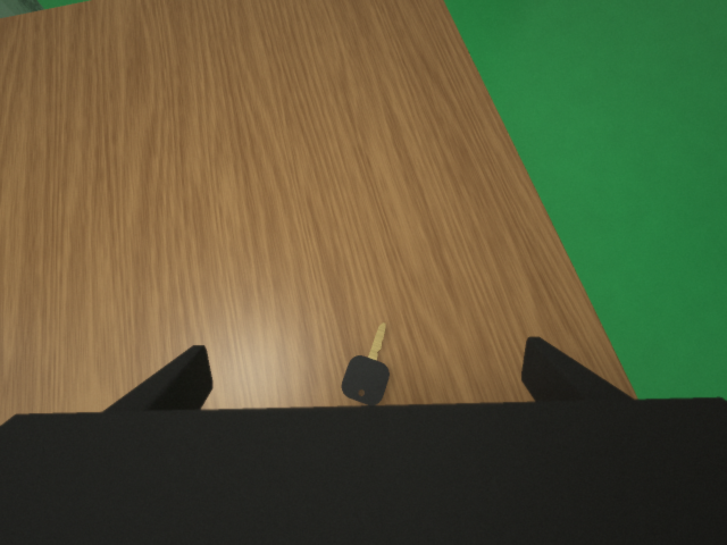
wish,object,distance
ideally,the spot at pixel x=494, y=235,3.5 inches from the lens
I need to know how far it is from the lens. Approximately 10.3 inches.
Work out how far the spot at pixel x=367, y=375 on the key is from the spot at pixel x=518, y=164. Approximately 7.9 inches.
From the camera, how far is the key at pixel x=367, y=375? Approximately 9 inches.
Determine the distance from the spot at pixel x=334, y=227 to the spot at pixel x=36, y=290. Approximately 8.5 inches.
